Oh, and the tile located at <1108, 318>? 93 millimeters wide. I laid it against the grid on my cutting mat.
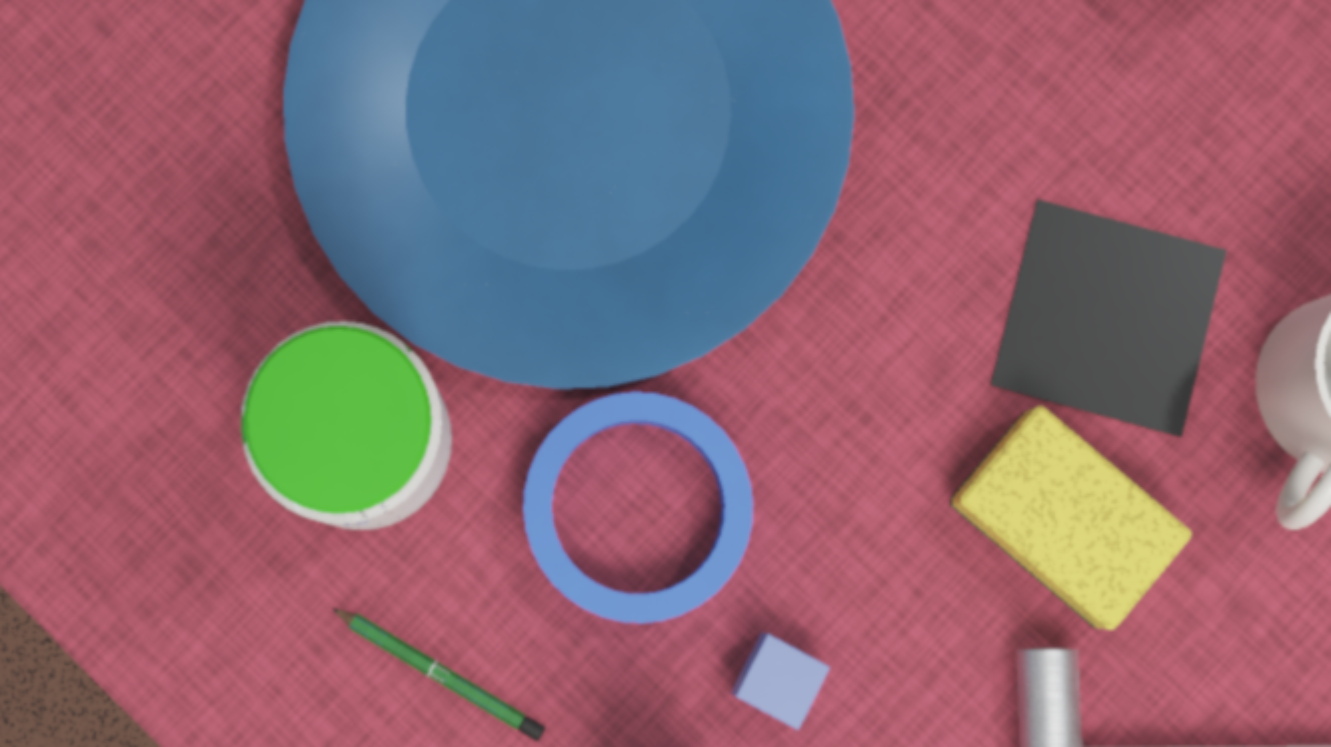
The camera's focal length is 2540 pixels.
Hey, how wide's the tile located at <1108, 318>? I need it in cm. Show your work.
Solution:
Actual span: about 9.3 cm (given)
Answer: 9.3 cm
